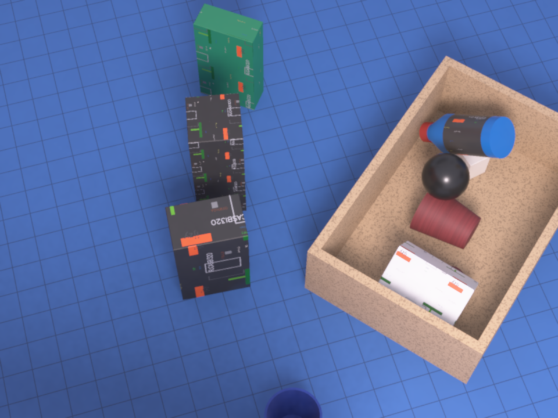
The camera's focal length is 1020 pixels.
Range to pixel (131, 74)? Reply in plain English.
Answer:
1.62 m from the camera.
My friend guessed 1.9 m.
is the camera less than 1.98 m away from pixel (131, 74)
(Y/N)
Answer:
Y
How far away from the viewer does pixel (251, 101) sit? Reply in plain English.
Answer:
Maybe 1.57 m.
